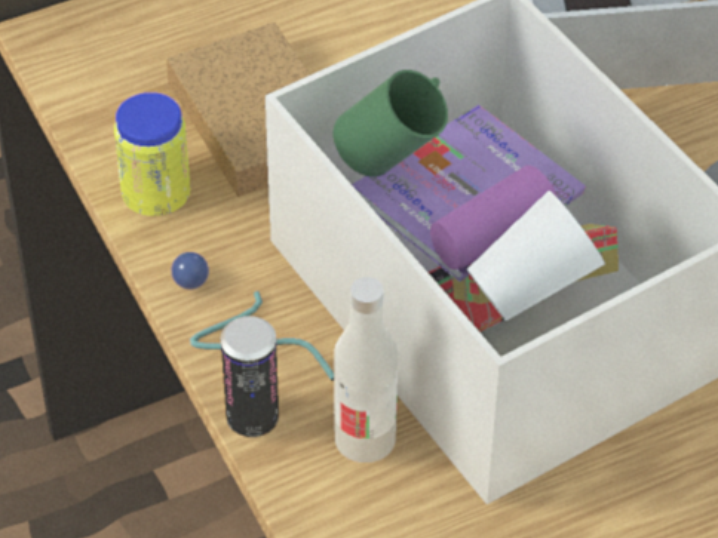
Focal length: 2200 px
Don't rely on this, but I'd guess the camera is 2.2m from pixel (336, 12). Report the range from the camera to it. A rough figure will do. 2.6m
